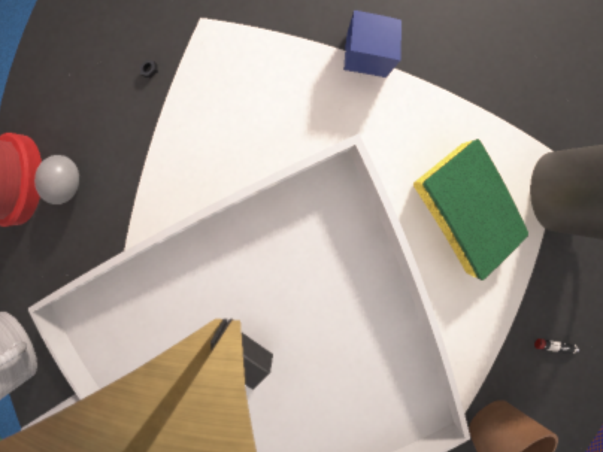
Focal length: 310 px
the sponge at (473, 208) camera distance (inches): 7.4
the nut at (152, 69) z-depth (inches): 7.6
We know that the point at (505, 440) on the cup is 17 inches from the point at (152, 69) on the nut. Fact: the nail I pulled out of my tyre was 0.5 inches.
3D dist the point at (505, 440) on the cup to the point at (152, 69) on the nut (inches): 17
